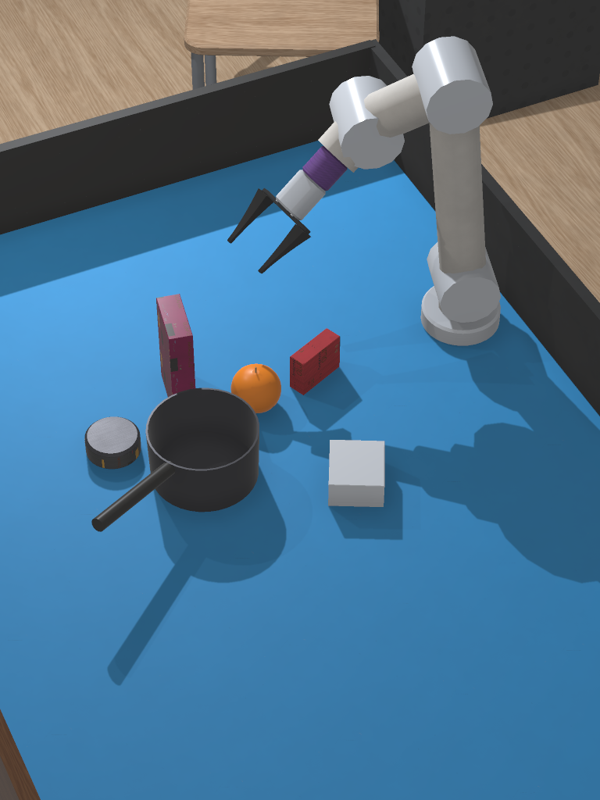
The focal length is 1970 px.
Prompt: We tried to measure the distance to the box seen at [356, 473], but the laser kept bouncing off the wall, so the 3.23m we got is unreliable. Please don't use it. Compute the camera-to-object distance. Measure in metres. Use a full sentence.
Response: The scene depth at the box seen at [356, 473] is 2.94m.

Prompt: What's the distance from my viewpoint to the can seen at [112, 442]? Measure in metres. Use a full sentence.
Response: Relative to the camera, the can seen at [112, 442] sits at a depth of 3m.

